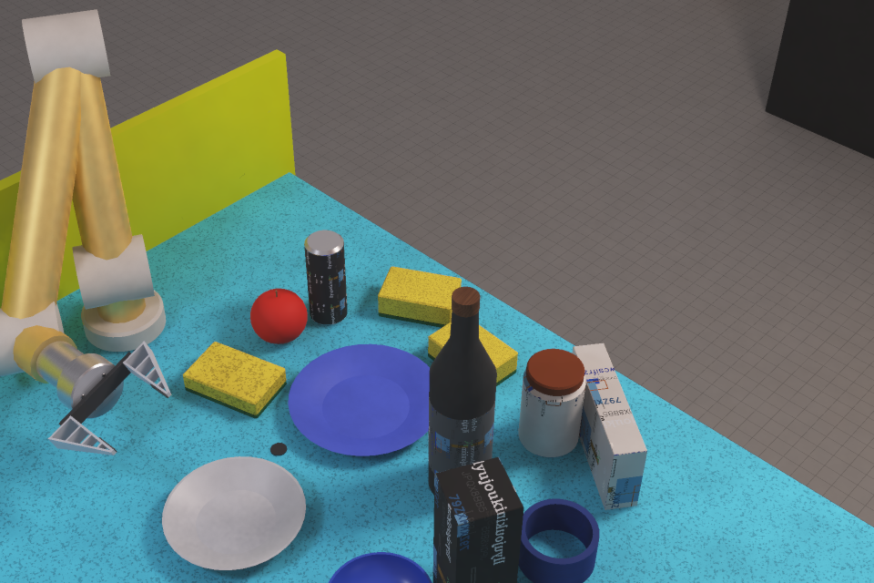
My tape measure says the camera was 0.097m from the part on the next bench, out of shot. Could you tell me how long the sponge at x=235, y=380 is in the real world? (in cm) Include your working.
Depth: about 154.2 cm
Endpoints: (194, 363), (276, 396)
Apparent span = sqrt((276 - 194)^2 + (396 - 363)^2) = 88 px
Focal length: about 1180 px
True span = depth * apparent span / focal length = 154.2 * 88 / 1180 = 11.5 cm
